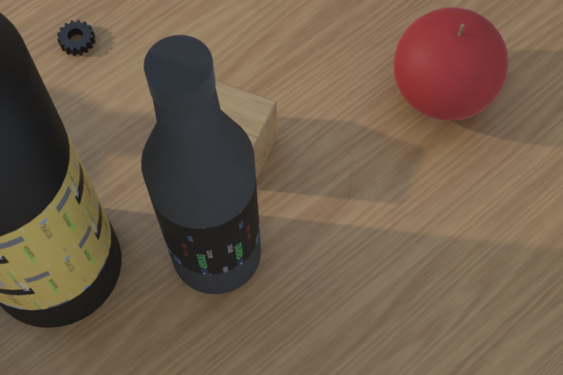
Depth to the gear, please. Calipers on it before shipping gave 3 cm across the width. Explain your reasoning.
Actual span = 3.0 cm (from the question)
Opposite edges: (59, 45), (93, 30)
Apparent span = √((93 − 59)² + (45 − 30)²) = 37 px
Focal length ≈ 870 px
Distance from the camera = focal length × actual span / apparent span = 870 × 3.0 / 37 = 70.5 cm
